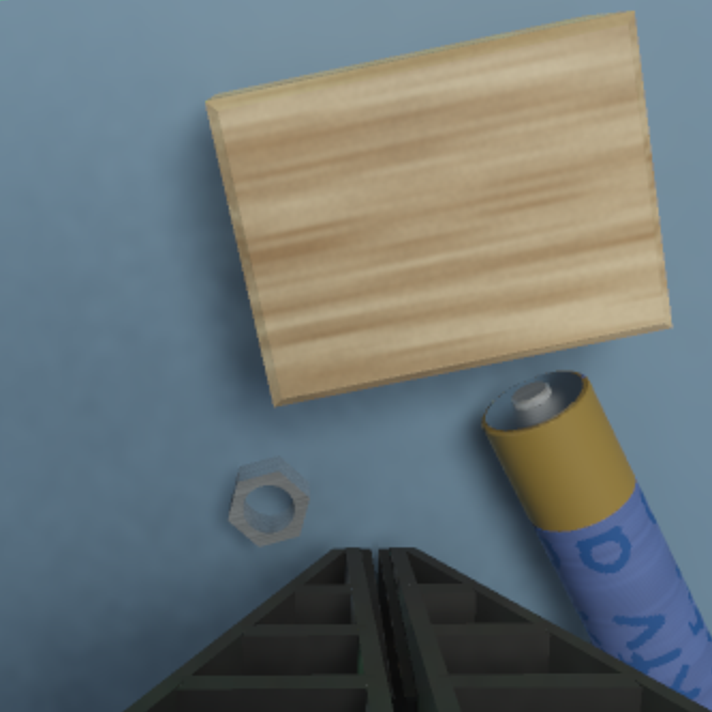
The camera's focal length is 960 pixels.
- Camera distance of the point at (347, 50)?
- It's roughly 114 millimeters from the lens.
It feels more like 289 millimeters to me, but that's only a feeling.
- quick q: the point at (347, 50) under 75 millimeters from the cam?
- No
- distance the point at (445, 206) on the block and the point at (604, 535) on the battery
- About 46 millimeters apart.
